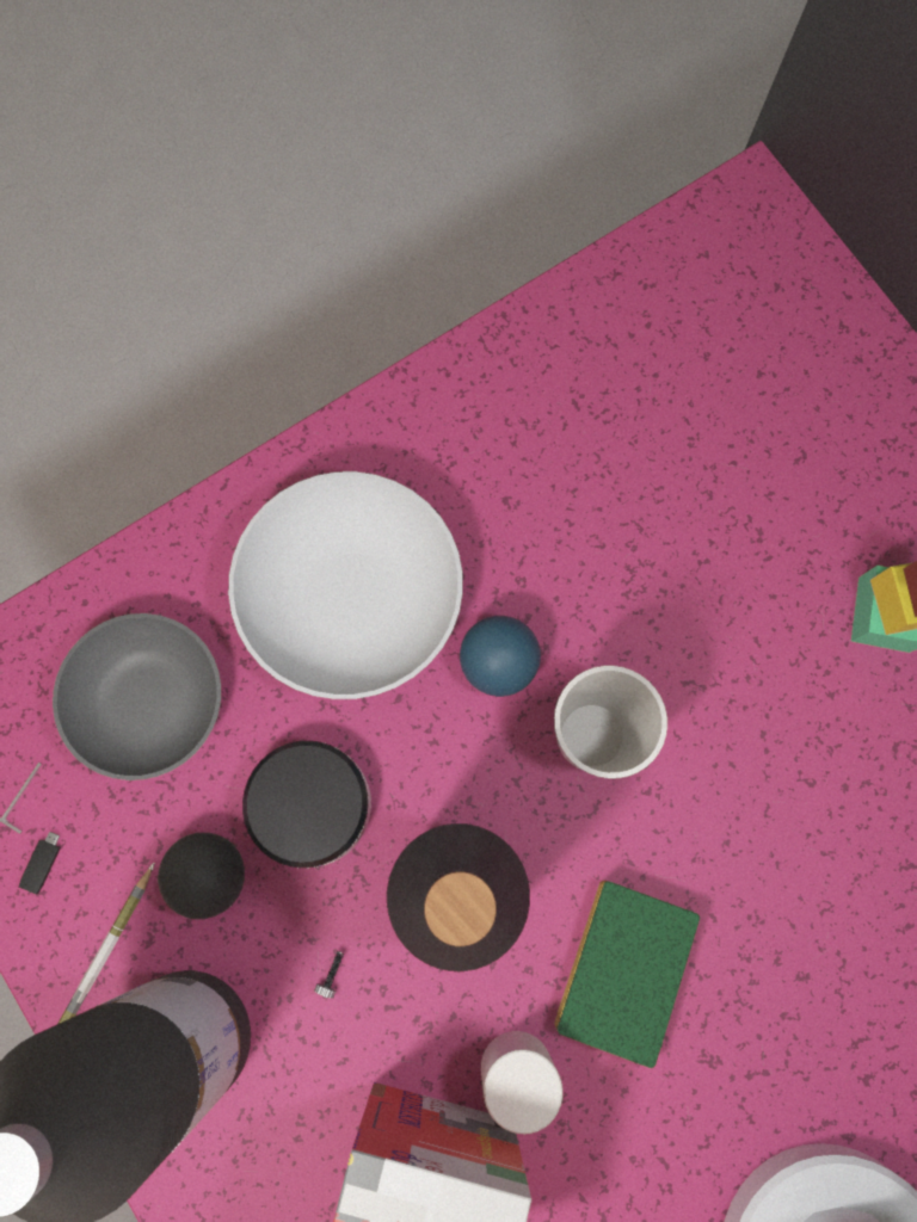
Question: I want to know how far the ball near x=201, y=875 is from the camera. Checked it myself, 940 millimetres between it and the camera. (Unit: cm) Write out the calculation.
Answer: Depth ~ 94.0 cm (given)
So the depth is 94.0 cm.
